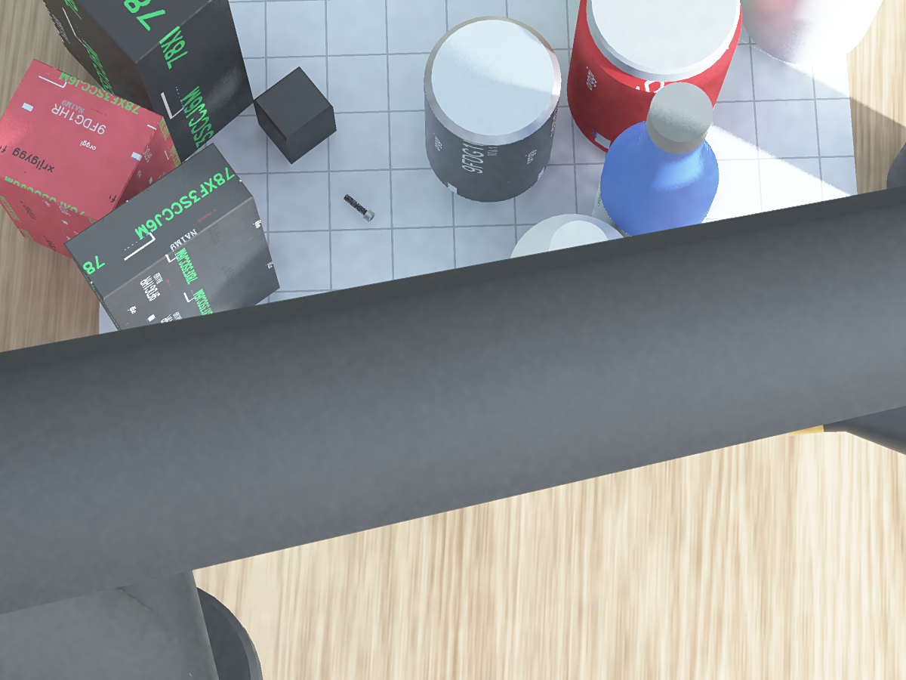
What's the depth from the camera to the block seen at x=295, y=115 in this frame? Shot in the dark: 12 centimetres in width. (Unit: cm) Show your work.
True size ≈ 4.1 cm
Edge pixels: (268, 135), (322, 94)
Size in the image = √((322 − 268)² + (135 − 94)²) = 68 px
Focal length ≈ 2070 px
Distance from the camera = focal length × true size ÷ size in the image = 2070 × 4.1 ÷ 68 = 124.8 cm
